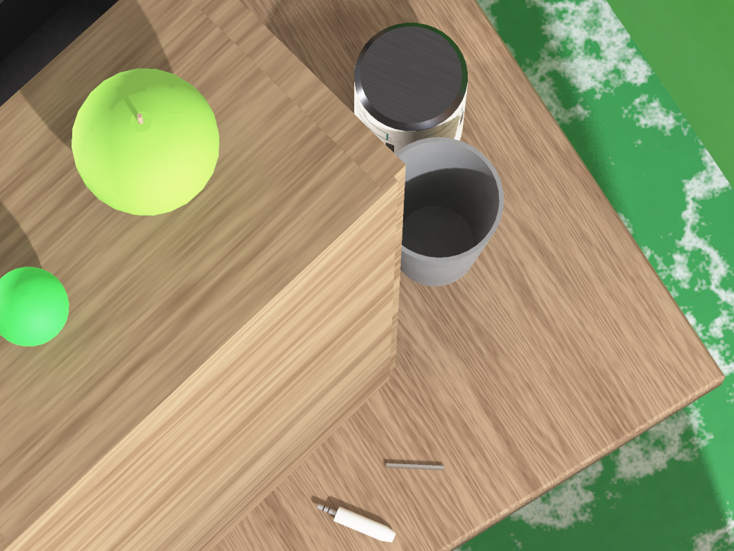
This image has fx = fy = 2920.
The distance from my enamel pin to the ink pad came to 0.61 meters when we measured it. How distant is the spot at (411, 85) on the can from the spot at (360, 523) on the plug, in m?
0.29 meters
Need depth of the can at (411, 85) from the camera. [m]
1.89 meters
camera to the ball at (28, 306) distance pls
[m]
1.44 meters
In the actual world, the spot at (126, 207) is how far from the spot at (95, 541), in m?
0.24 meters
